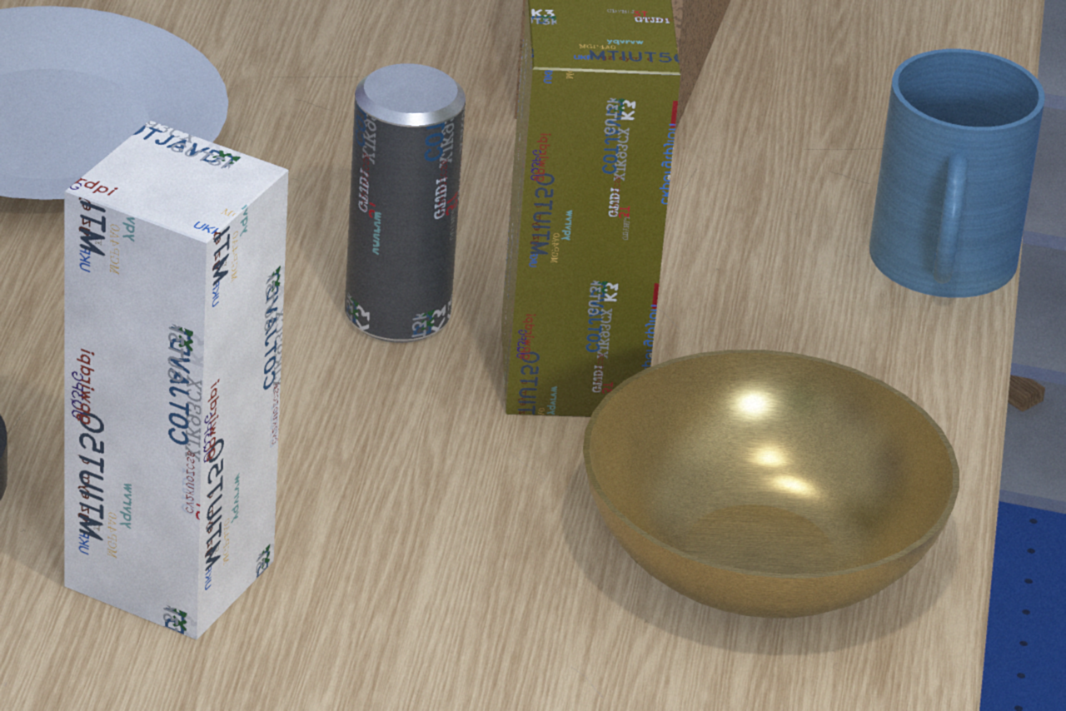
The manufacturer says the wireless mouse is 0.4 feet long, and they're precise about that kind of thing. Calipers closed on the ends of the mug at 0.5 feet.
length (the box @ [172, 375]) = 0.9 feet
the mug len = 0.5 feet
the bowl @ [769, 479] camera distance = 7.7 feet
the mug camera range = 8 feet
